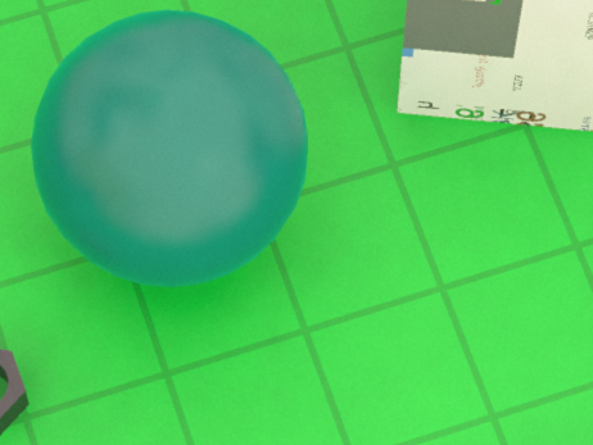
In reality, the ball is 0.056 m wide.
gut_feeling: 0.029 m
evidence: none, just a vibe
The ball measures 0.056 m across.
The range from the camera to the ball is 0.513 m.
